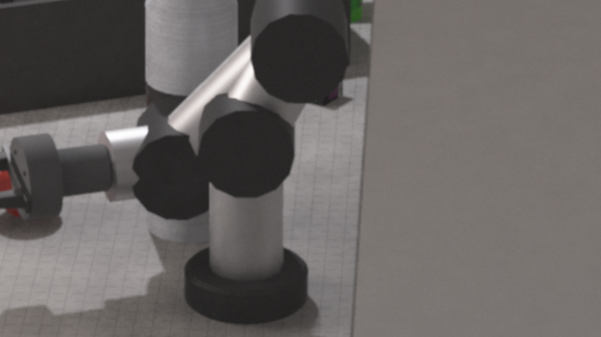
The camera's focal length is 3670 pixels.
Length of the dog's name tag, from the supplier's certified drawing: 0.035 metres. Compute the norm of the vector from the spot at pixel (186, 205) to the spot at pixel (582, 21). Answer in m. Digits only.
3.32
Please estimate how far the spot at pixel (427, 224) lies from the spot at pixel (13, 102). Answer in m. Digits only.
2.08
